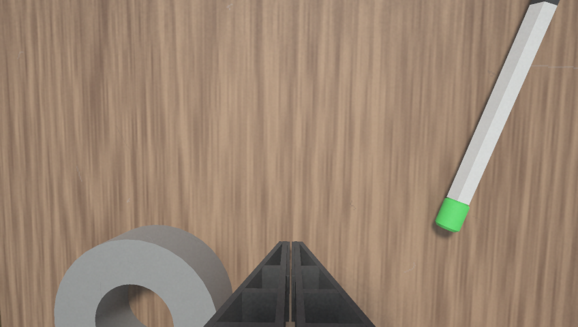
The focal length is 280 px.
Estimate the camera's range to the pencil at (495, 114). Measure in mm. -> 100
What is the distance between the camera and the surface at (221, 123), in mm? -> 118
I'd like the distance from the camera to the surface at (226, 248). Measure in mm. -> 122
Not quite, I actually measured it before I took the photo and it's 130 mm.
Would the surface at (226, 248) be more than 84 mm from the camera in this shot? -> yes
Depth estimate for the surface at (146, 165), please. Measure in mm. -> 131
